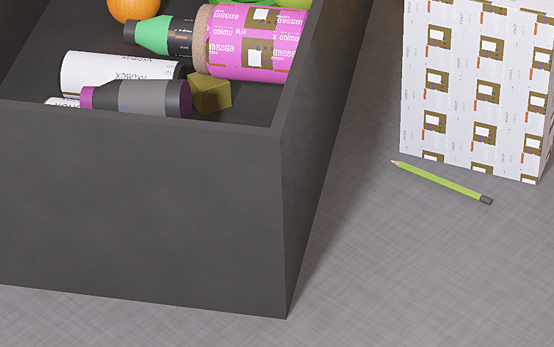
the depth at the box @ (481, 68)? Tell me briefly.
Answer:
Relative to the camera, the box @ (481, 68) sits at a depth of 1.41 m.
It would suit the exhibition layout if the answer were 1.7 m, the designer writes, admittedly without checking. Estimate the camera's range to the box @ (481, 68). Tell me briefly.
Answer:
The camera is separated from the box @ (481, 68) by 1.41 m.
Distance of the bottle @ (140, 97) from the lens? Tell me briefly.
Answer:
The camera sees the bottle @ (140, 97) at a depth of 1.42 m.
